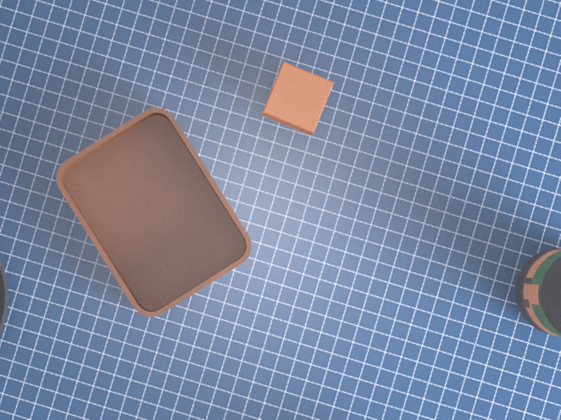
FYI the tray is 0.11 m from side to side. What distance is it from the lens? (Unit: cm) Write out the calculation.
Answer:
True span = 11.0 cm, as given
Opposite edges: (97, 247), (210, 176)
Span in pixels = √((210 - 97)² + (247 - 176)²) = 133 px
Focal length ≈ 2300 px
Distance from the camera = focal length · true span / span in pixels = 2300 · 11.0 / 133 = 190.2 cm
